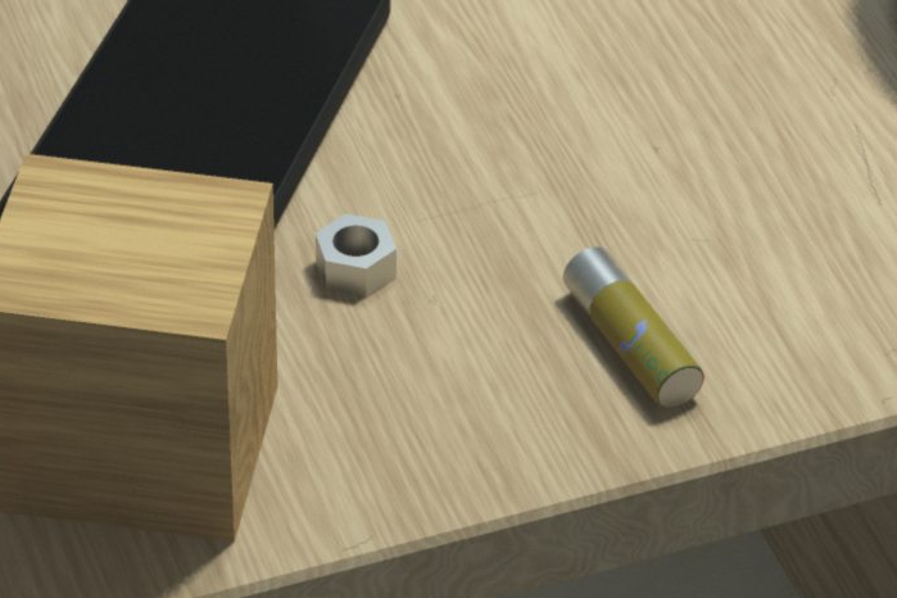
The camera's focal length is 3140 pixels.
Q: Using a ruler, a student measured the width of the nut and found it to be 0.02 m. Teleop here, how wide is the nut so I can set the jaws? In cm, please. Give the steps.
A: Real span ≈ 2.0 cm (as stated)
So the width is 2.0 cm.
